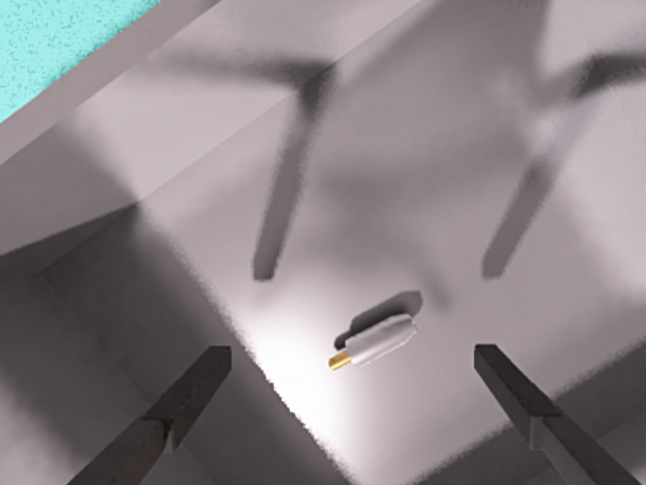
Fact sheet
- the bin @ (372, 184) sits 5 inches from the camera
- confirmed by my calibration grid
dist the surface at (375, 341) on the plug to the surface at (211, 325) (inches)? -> 2.9 inches
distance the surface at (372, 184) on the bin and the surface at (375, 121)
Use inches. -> I get 1 inch.
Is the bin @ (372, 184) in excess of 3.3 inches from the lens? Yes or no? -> yes
